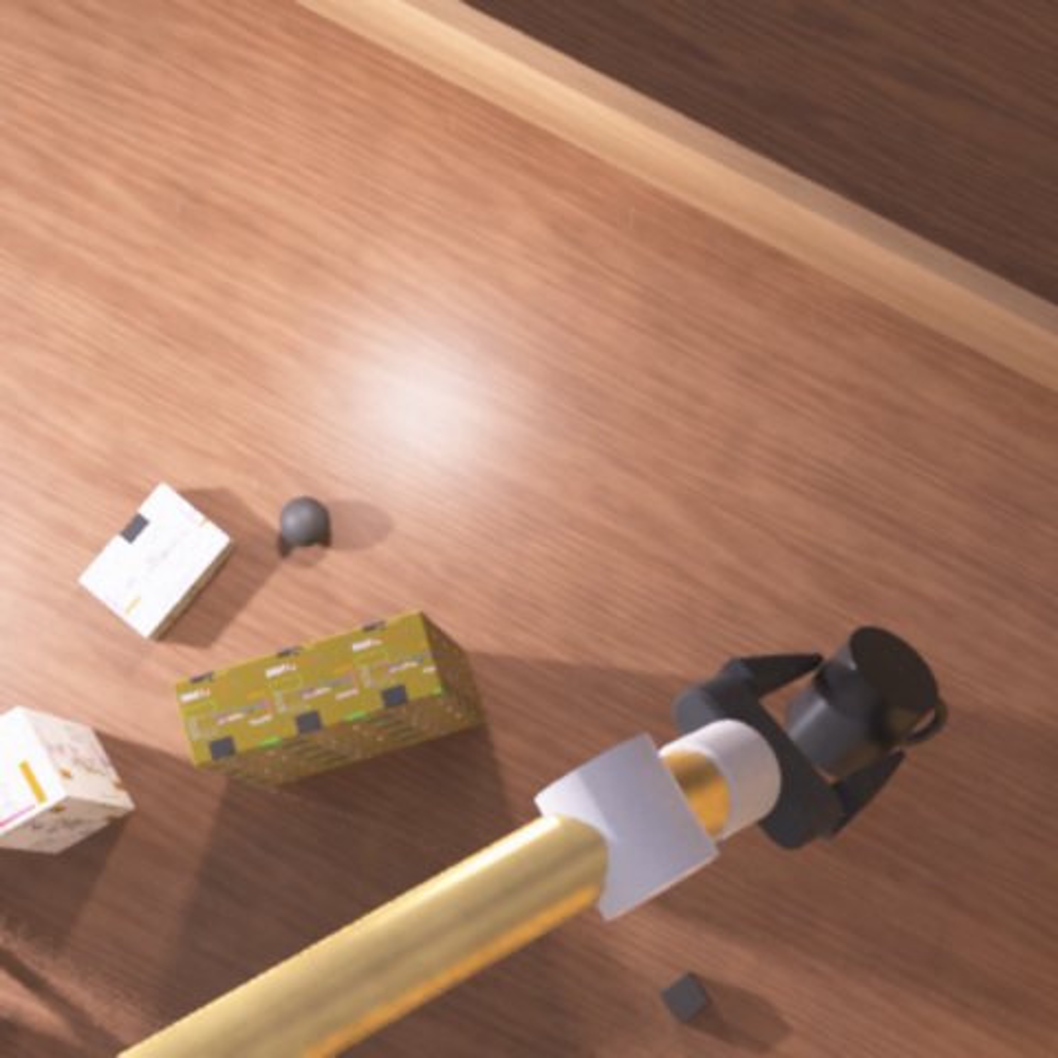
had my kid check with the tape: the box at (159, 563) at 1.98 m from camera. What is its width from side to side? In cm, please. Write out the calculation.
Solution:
Distance from the camera ~ 198.0 cm (as stated)
Edges: (116, 612), (199, 514)
Size in the image = sqrt((199 - 116)**2 + (612 - 514)**2) = 128 px
Focal length ~ 2870 px
True size = distance from the camera * size in the image / focal length = 198.0 * 128 / 2870 = 8.8 cm
